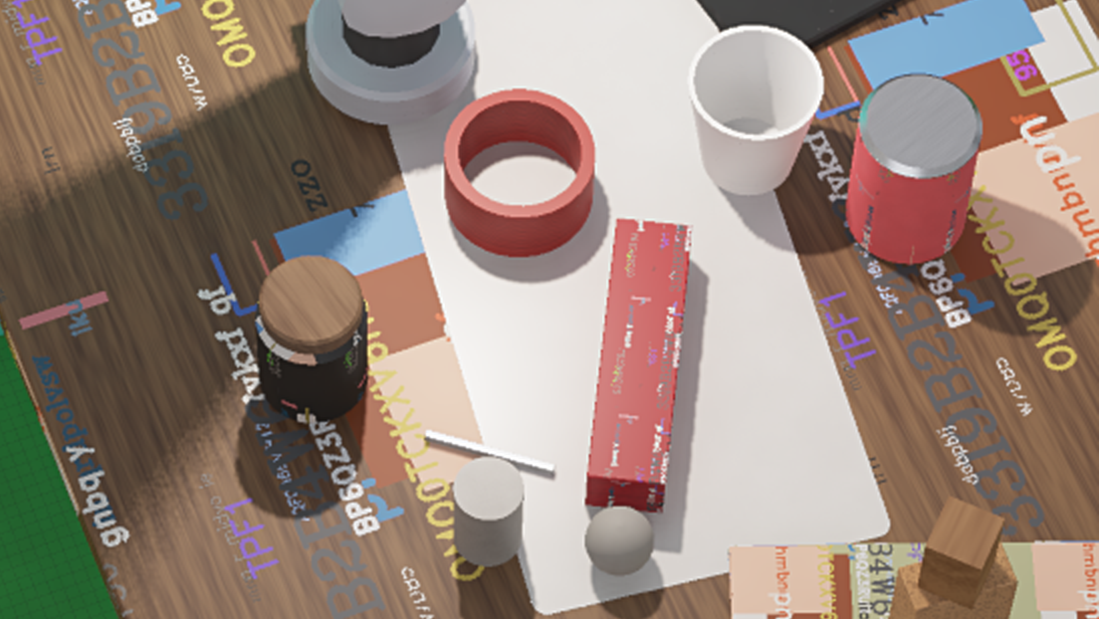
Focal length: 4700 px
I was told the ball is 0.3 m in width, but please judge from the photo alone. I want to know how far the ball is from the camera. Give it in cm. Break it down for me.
True span ≈ 4.0 cm
Edge pixels: (585, 540), (653, 540)
Apparent span = 653 - 585 = 68 px
Distance = focal length · true span / apparent span = 4700 · 4.0 / 68 = 276.5 cm
